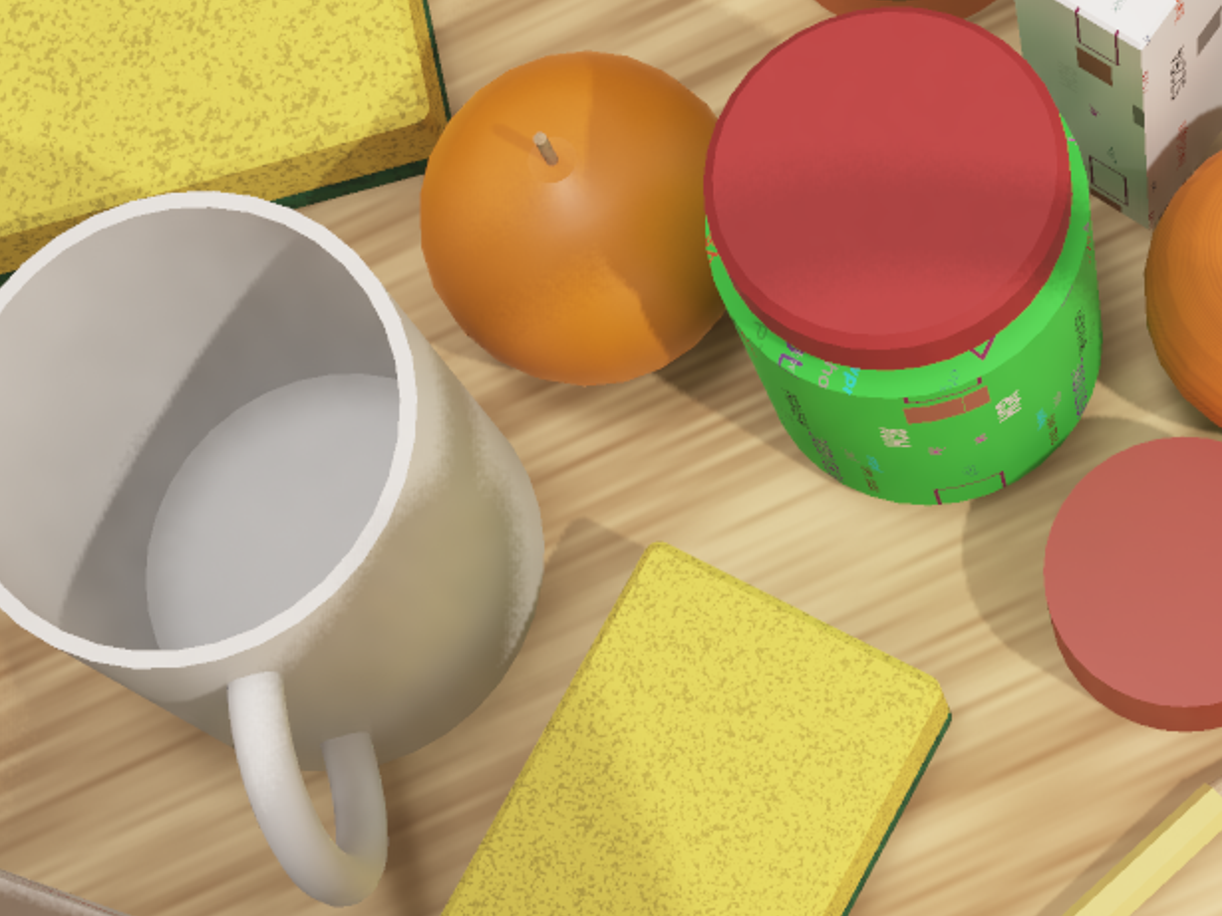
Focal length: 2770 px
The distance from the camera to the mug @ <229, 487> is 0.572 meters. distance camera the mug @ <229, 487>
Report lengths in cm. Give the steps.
Depth = 57.2 cm (given)
No estimate is needed, so the answer is 57.2 cm.
